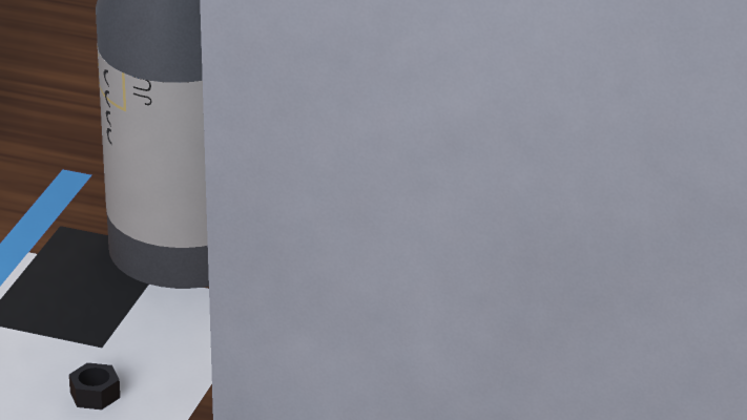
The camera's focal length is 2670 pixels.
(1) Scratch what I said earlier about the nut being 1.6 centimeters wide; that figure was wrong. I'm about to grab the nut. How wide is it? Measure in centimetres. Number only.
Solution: 1.4
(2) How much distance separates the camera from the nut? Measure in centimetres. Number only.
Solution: 76.7
